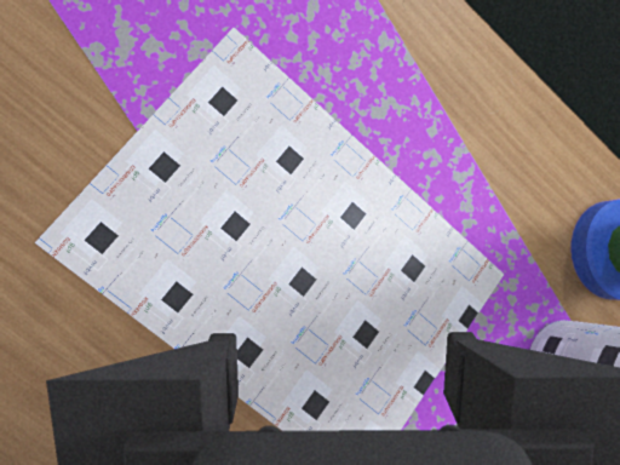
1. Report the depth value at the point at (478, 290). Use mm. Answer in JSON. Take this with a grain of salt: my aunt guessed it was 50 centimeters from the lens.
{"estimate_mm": 467}
